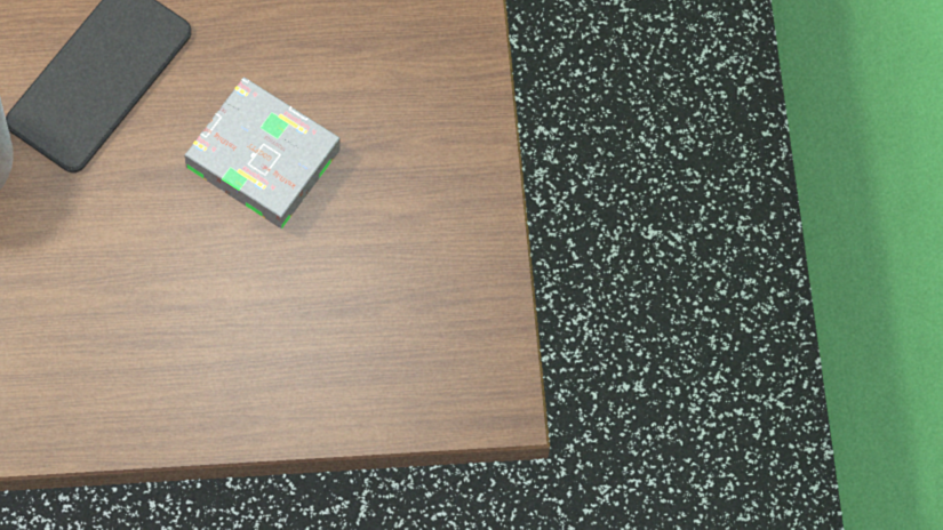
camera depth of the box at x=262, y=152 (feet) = 7
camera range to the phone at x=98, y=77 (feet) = 7.2
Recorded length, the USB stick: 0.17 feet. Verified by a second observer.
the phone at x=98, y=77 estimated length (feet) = 0.5
